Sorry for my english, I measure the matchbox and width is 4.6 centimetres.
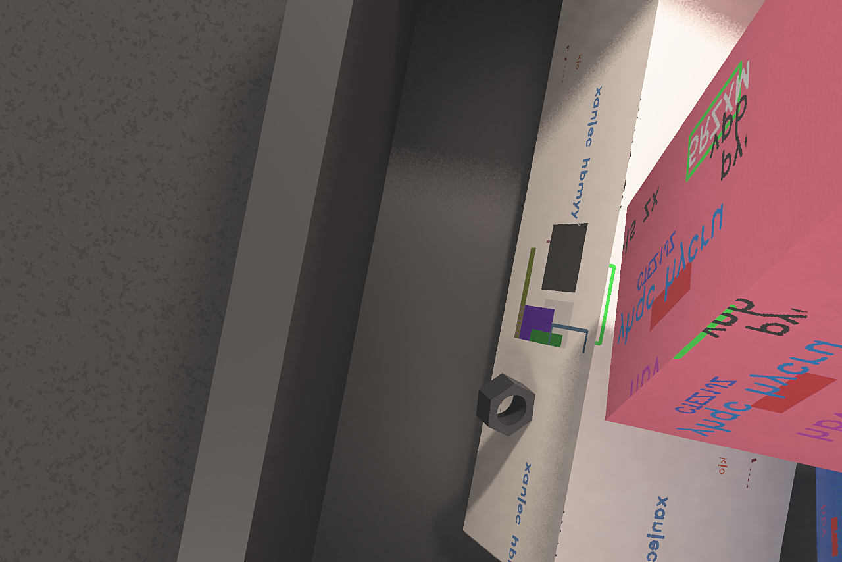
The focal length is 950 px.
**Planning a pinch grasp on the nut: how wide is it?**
Approximately 2 centimetres

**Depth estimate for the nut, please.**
Approximately 30.5 centimetres

